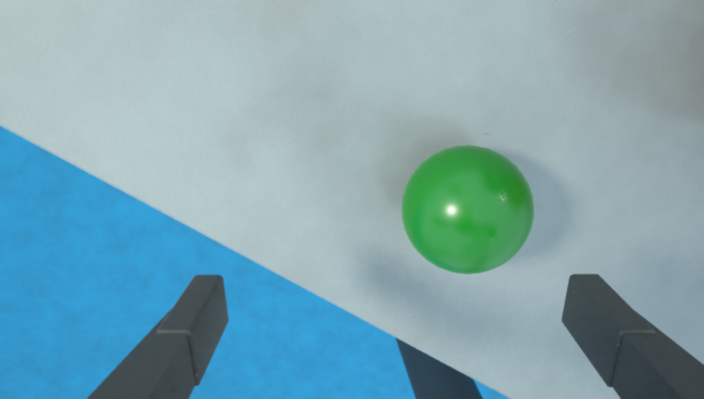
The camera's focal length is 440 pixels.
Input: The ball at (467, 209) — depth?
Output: 153 millimeters.
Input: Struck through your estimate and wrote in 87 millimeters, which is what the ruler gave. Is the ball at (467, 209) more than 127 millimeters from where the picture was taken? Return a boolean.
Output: False
